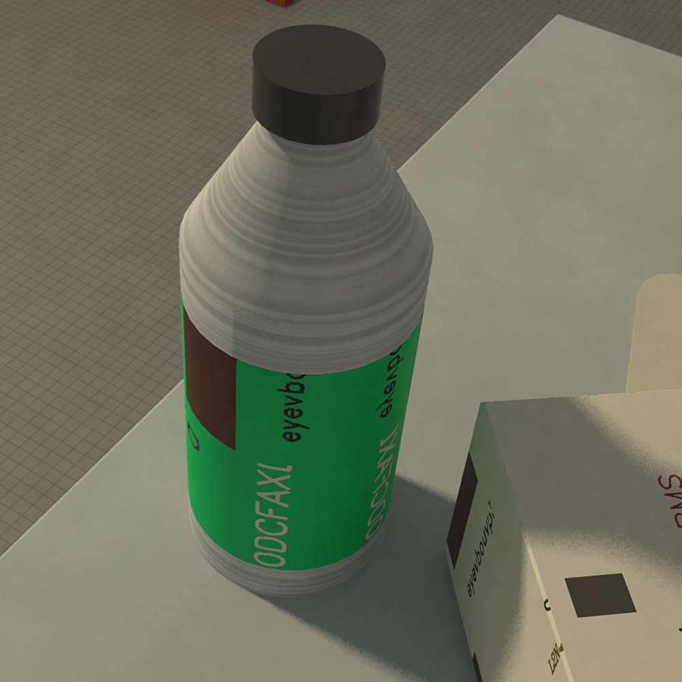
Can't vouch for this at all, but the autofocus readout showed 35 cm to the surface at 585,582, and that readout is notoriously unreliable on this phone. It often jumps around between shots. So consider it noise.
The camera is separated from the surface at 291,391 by 27.6 cm.
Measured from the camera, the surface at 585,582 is 26.6 cm away.
